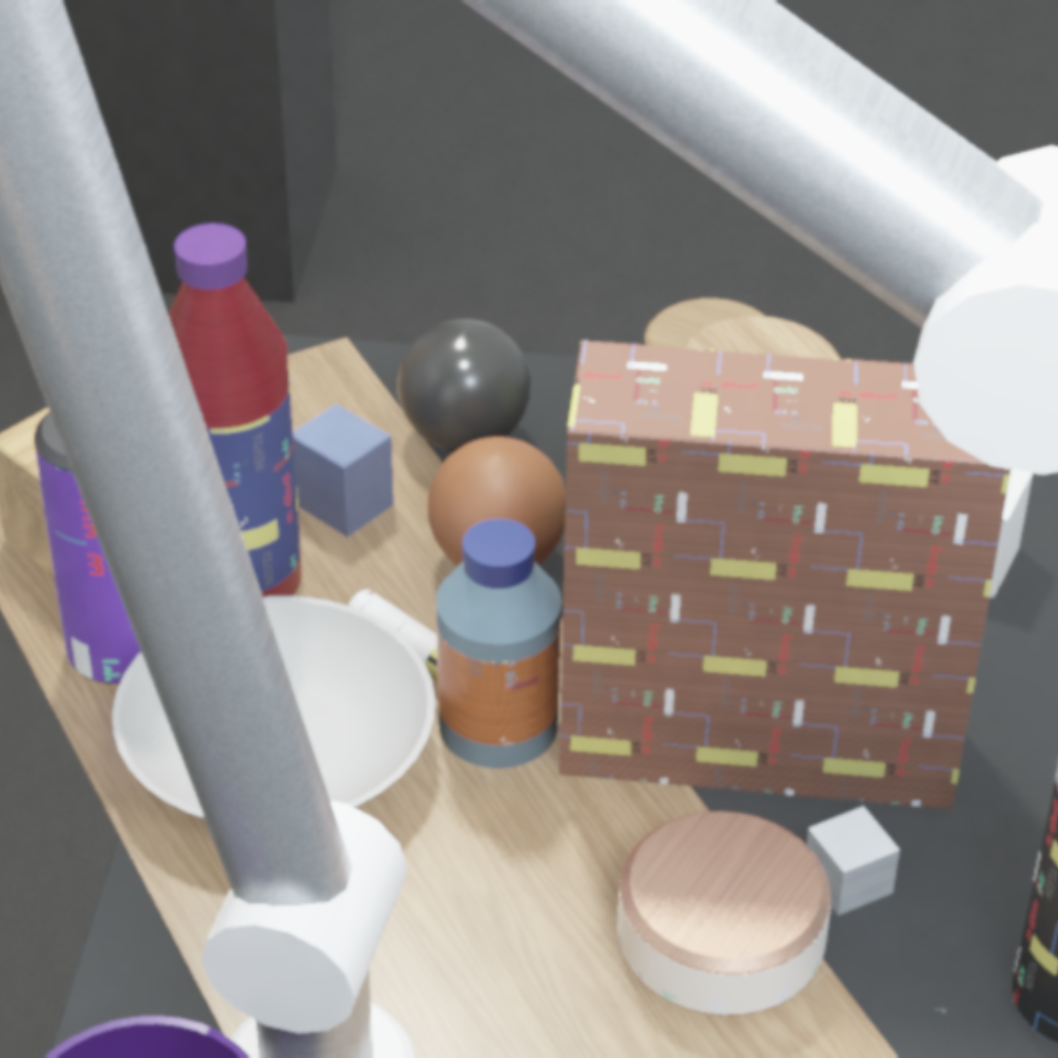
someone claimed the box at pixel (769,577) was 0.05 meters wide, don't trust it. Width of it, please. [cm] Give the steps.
Depth: about 102.1 cm
Edges: (564, 554), (989, 591)
Size in pixels = sqrt((989 - 564)^2 + (591 - 554)^2) = 427 px
Focal length: about 2540 px
Real size = depth * size in pixels / focal length = 102.1 * 427 / 2540 = 17.2 cm
